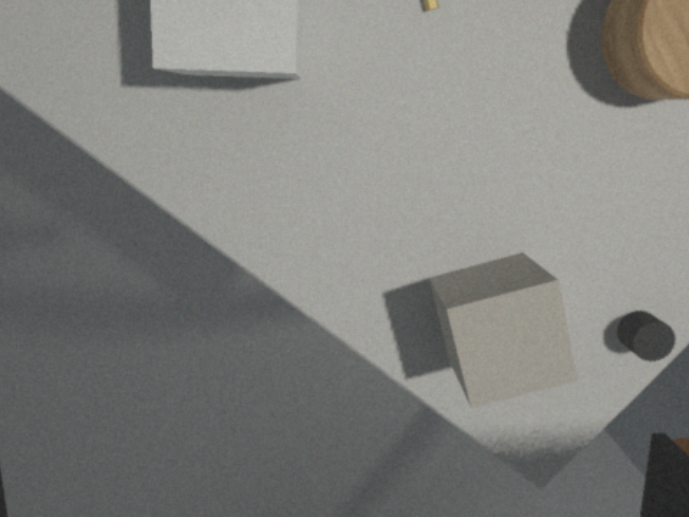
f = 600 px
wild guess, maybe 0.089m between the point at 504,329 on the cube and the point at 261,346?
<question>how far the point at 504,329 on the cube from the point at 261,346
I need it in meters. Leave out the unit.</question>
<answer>1.076</answer>
